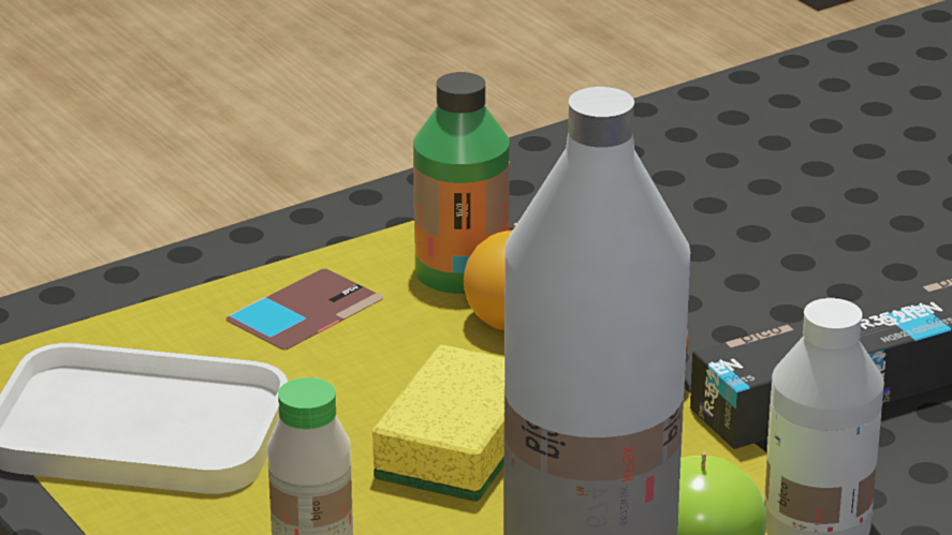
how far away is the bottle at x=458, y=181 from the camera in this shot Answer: 1.75 m
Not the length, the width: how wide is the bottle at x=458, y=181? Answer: 0.06 m
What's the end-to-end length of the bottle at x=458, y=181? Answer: 0.14 m
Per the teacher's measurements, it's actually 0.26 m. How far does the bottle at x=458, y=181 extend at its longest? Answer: 0.26 m
